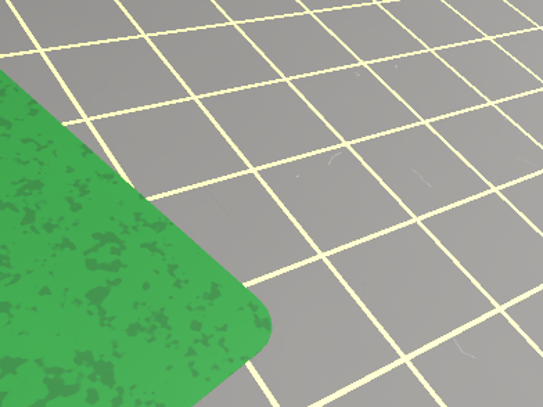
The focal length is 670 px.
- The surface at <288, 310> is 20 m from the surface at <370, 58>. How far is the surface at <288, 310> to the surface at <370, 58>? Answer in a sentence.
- About 20.4 centimeters, going by the photo. Is 20 m a typo?
